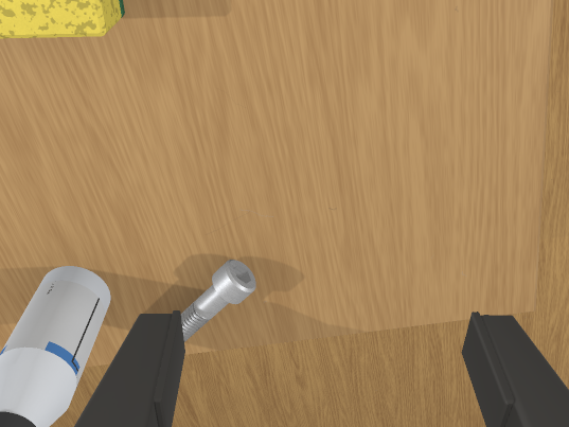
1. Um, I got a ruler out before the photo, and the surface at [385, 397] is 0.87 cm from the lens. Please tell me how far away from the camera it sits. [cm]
About 137.3 cm, going by the photo. Is 0.87 cm a typo?
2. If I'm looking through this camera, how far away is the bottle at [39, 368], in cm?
Approximately 30.4 cm
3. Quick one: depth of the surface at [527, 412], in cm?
Approximately 10.6 cm
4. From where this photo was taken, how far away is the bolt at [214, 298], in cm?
Approximately 36.1 cm
